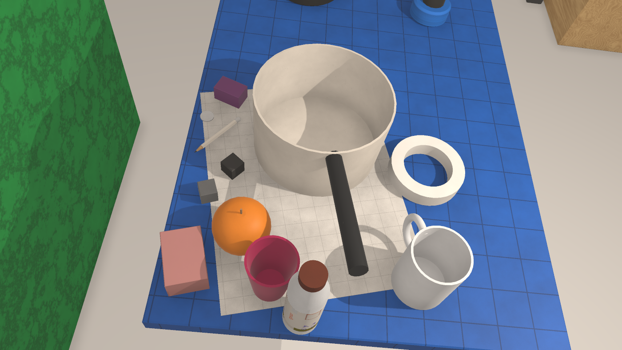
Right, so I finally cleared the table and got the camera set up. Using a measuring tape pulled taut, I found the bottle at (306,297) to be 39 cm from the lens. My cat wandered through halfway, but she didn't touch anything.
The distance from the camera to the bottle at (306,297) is 39 cm.
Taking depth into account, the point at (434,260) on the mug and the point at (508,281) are 8 cm apart.
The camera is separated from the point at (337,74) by 59 cm.
